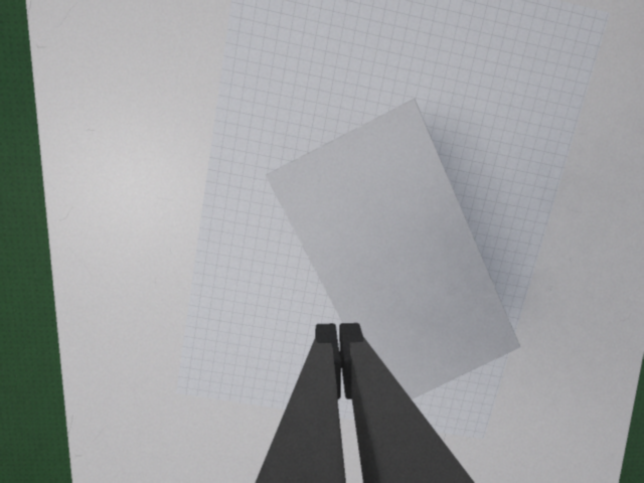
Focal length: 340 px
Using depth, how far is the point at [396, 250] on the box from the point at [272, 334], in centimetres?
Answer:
~14 cm
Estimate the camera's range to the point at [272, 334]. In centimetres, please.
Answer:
~29 cm
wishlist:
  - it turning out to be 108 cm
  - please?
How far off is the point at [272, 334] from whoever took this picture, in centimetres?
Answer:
~29 cm
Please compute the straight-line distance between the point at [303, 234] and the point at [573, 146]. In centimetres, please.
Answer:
~24 cm
